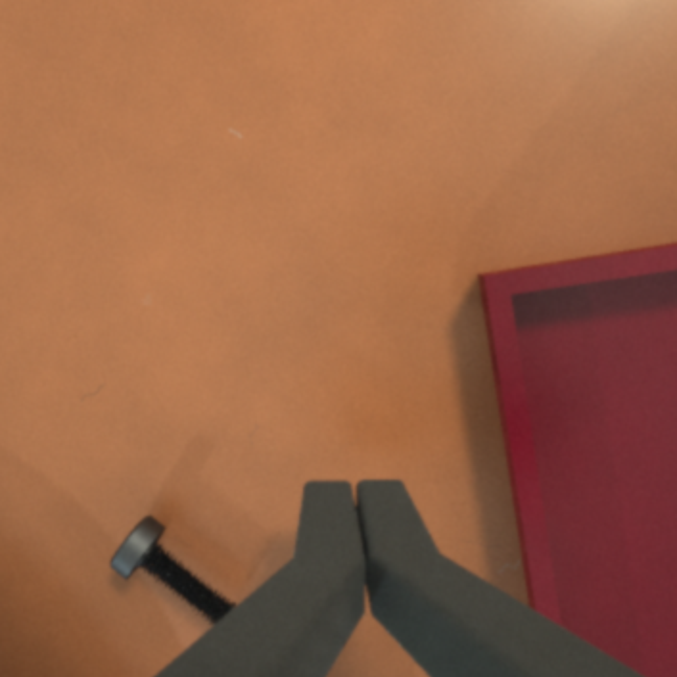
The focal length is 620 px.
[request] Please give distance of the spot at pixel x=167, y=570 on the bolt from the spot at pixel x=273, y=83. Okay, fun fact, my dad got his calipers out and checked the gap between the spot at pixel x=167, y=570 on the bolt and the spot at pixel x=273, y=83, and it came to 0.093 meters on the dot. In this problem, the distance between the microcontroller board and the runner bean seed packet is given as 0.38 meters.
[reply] According to the information above, 0.093 meters.
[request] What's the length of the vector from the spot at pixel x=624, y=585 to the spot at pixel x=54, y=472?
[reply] 0.109 meters
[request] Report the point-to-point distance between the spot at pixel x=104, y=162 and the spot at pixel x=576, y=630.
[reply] 0.122 meters
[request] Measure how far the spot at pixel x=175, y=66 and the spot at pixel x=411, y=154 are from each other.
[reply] It comes to 0.048 meters.
